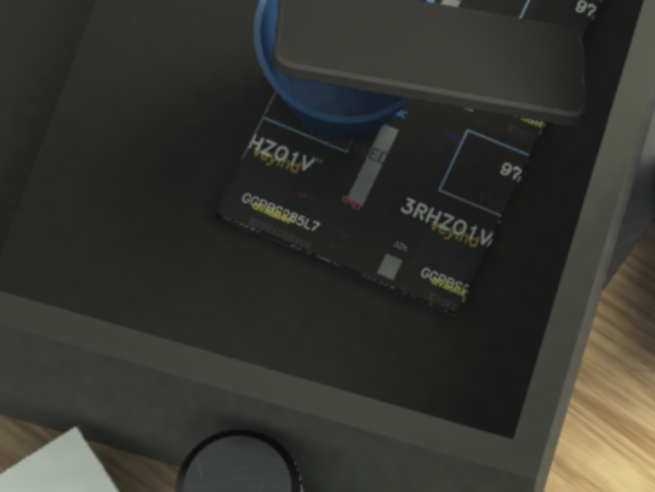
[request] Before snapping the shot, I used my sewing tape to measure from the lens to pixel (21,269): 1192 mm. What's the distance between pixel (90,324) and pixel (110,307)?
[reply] 179 mm
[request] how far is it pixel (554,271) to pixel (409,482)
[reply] 178 mm
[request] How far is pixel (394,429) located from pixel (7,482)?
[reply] 216 mm
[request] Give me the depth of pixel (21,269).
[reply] 1192 mm
